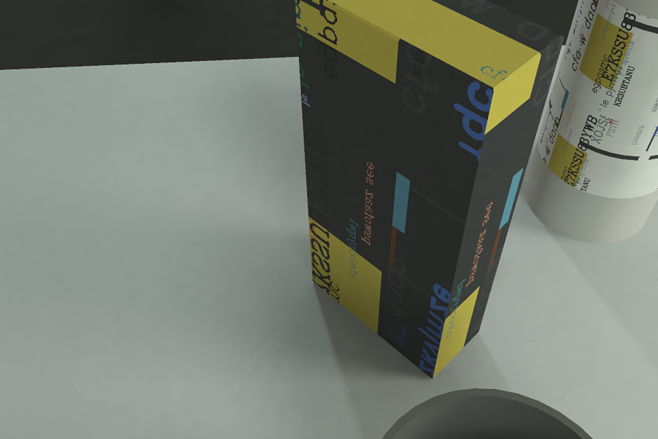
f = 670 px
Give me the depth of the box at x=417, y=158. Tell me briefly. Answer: The box at x=417, y=158 sits about 0.251 m away.
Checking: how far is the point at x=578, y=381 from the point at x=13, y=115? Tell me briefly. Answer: Close to 0.415 m.
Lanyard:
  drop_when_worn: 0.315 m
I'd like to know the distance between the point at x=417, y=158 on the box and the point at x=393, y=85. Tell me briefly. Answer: ~0.03 m
